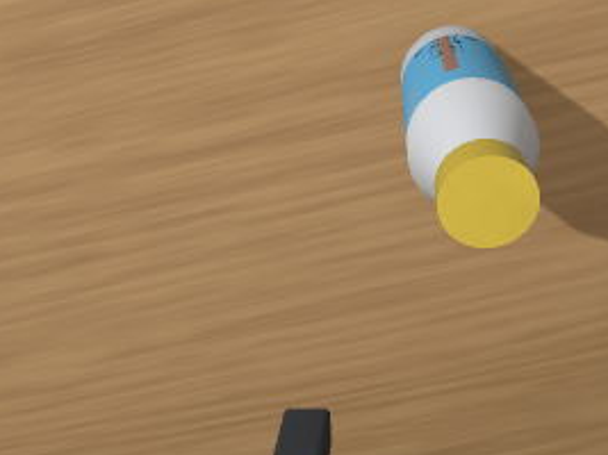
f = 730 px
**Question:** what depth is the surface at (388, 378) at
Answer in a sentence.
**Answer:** The camera sees the surface at (388, 378) at a depth of 0.397 meters.

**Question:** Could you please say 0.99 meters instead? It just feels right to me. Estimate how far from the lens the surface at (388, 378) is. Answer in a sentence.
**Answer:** The range from the camera to the surface at (388, 378) is 0.397 meters.

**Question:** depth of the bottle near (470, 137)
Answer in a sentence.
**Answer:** The range from the camera to the bottle near (470, 137) is 0.215 meters.

